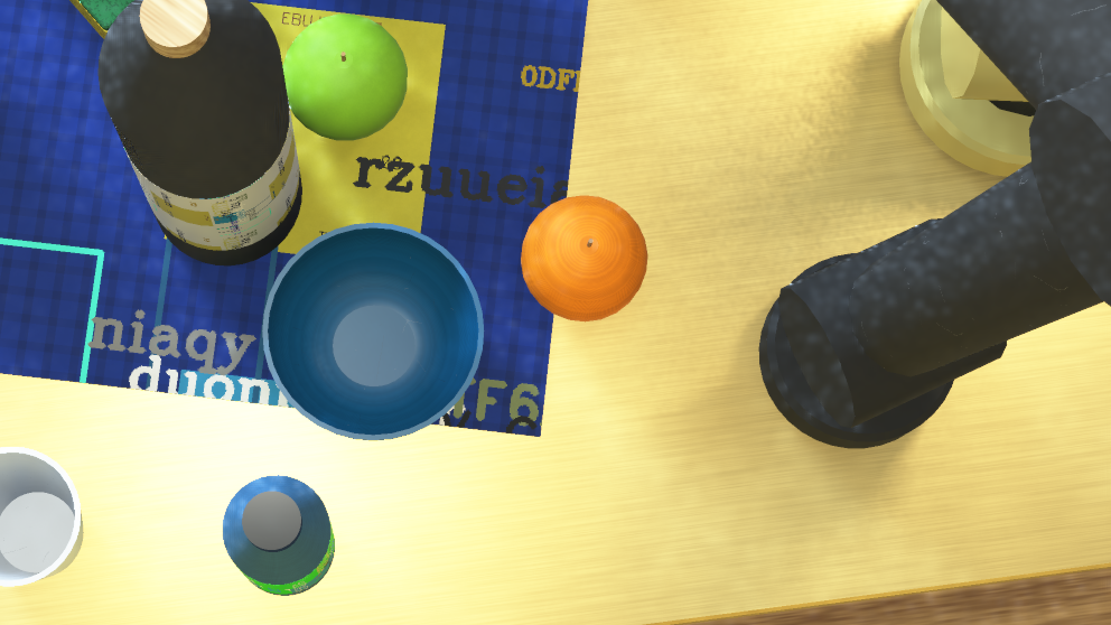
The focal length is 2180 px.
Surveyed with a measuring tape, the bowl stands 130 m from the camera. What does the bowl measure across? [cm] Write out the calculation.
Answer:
130 m can't be right, so I'll go by the picture.
Distance ≈ 121.8 cm
Edge pixels: (295, 254), (450, 408)
Apparent size = √((450 − 295)² + (408 − 254)²) = 218 px
Actual size = distance × apparent size ÷ focal length = 121.8 × 218 ÷ 2180 = 12.2 cm
